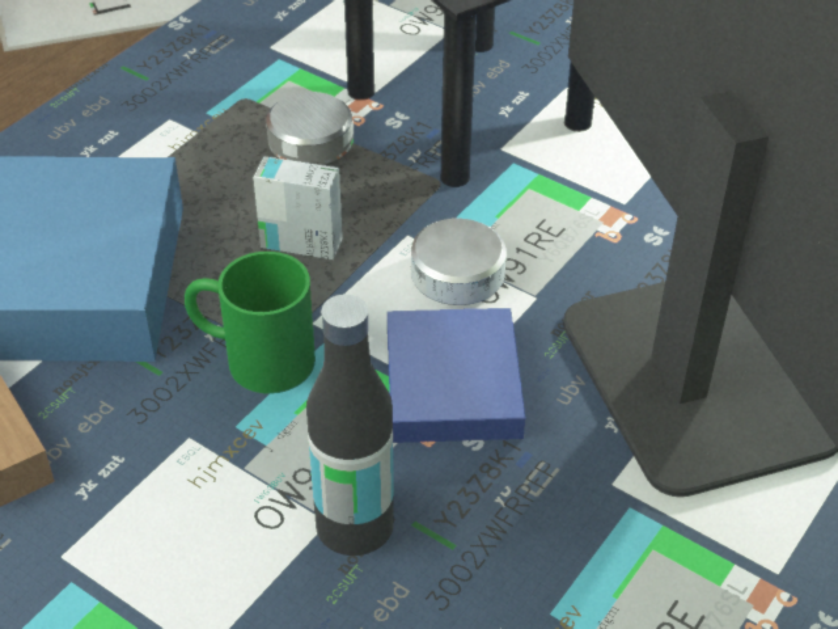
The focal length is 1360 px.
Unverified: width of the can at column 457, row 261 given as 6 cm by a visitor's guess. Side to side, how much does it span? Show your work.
Depth ≈ 120.1 cm
Opposite edges: (411, 262), (504, 262)
Apparent span = 504 - 411 = 93 px
Real span = depth × apparent span / focal length = 120.1 × 93 / 1360 = 8.2 cm
